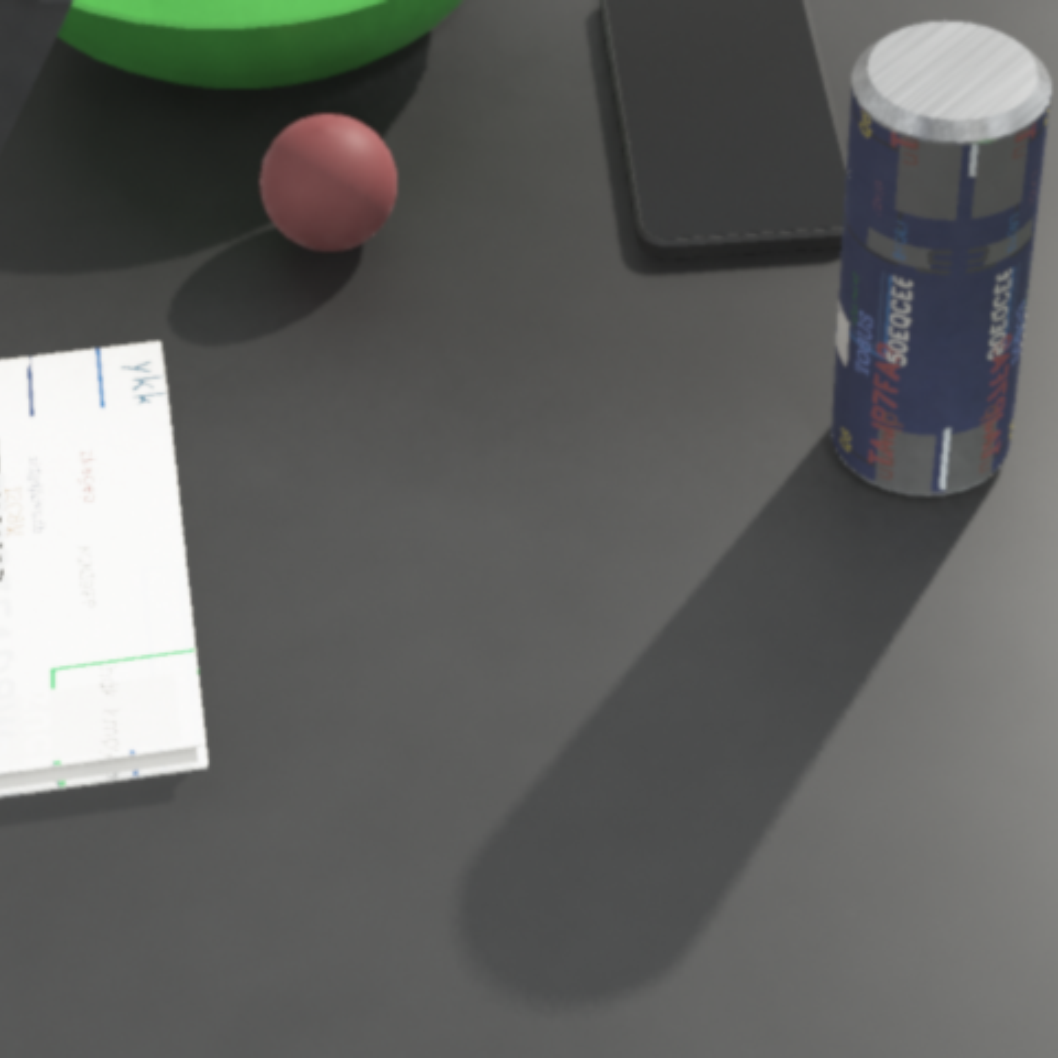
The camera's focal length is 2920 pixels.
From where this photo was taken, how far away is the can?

About 78.4 centimeters.

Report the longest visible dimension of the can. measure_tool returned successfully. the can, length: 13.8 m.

I think there's been a mix-up: it looks like 13.8 centimeters, not 13.8 m.

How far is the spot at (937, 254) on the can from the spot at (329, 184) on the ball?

About 21.5 centimeters.

